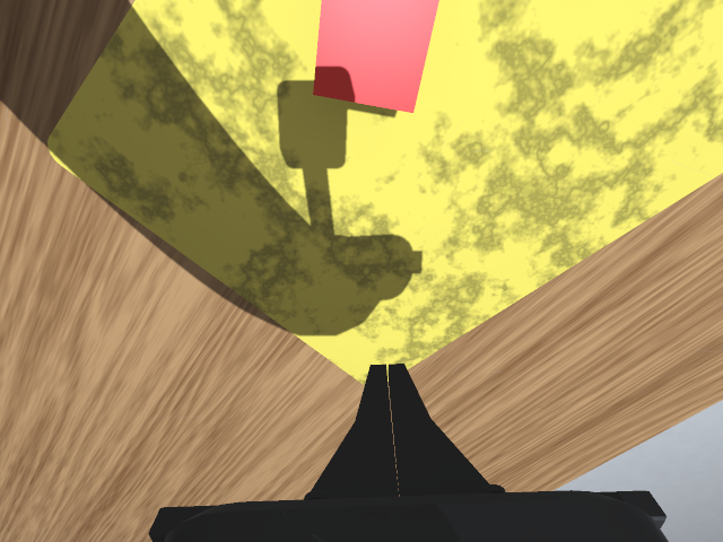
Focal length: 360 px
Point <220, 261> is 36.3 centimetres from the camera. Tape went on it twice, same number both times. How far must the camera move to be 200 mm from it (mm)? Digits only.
163

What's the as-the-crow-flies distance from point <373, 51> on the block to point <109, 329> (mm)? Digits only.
398

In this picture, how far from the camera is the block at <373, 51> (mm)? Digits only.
215

